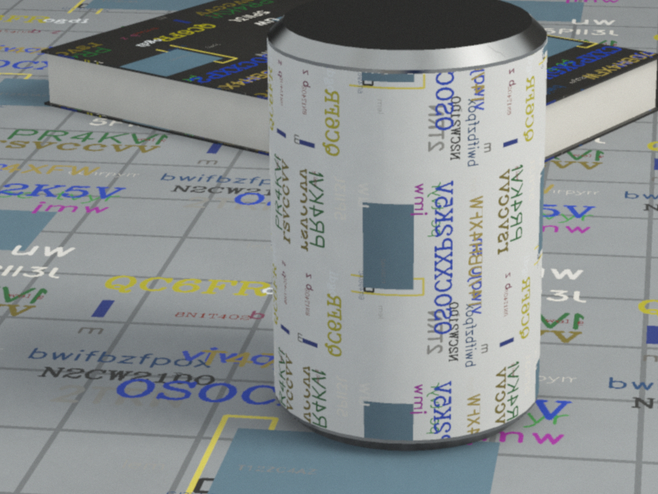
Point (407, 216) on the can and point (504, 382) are 58 millimeters apart.
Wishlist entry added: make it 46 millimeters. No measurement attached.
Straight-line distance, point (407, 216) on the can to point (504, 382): 58 millimeters.
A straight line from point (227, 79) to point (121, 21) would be 201 millimeters long.
